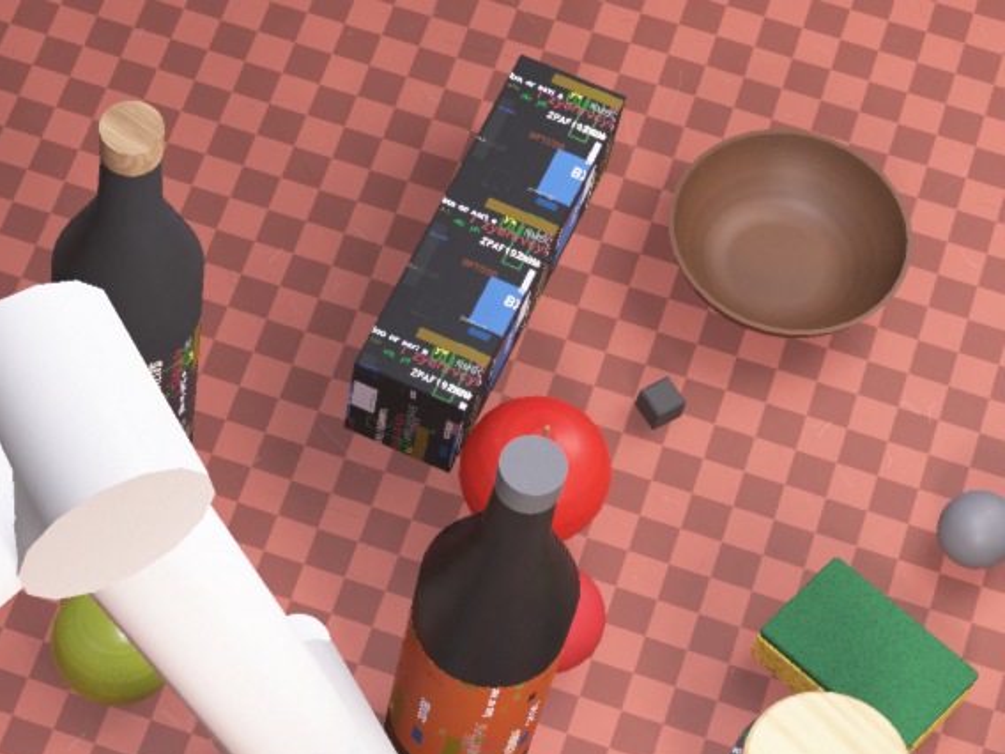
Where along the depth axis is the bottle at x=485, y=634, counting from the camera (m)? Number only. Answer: 1.38
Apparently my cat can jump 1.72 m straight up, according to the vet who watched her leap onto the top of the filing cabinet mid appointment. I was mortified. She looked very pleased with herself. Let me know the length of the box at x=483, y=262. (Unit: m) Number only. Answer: 0.23
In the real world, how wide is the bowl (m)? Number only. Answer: 0.13
